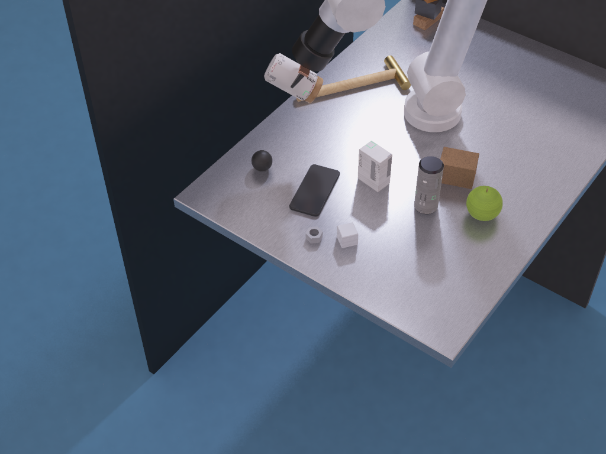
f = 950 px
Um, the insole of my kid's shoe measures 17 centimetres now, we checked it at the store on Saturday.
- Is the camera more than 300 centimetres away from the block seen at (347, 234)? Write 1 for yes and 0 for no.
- 0
